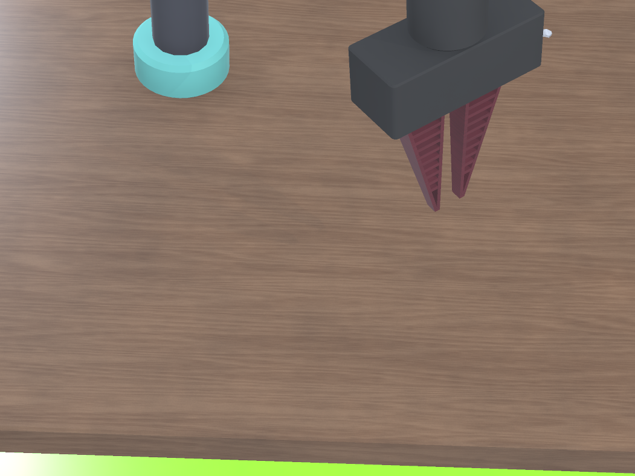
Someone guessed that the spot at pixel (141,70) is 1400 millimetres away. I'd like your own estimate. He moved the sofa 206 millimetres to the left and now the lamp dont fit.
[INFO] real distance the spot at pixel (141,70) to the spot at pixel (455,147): 324 millimetres
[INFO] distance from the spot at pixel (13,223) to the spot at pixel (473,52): 398 millimetres
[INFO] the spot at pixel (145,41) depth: 1212 millimetres
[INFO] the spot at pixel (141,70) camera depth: 1214 millimetres
